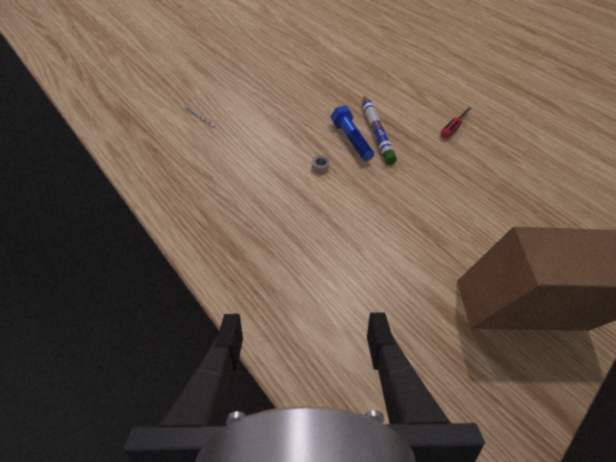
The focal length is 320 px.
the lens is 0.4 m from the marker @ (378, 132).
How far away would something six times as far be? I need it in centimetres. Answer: 240 centimeters.
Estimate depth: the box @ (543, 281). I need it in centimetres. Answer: 20.7 centimeters.
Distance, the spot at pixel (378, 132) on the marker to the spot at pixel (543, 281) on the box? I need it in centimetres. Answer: 25.5 centimeters.
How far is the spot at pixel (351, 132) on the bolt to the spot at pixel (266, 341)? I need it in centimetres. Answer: 25.6 centimeters.
